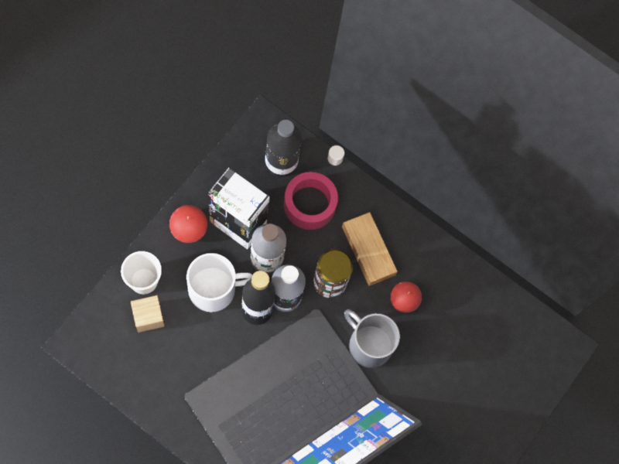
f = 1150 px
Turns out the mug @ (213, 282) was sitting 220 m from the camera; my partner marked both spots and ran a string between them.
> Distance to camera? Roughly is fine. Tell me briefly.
I think there's been a mix-up: it looks like 224 cm, not 220 m.
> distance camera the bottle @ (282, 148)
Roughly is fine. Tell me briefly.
About 219 cm.
